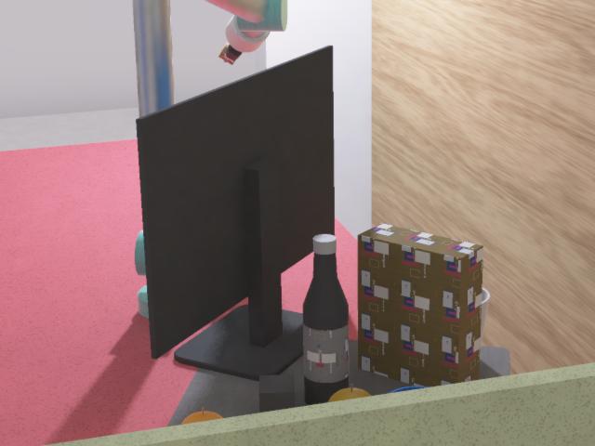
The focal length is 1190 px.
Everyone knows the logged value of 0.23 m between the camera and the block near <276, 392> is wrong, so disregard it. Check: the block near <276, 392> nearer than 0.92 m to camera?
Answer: No
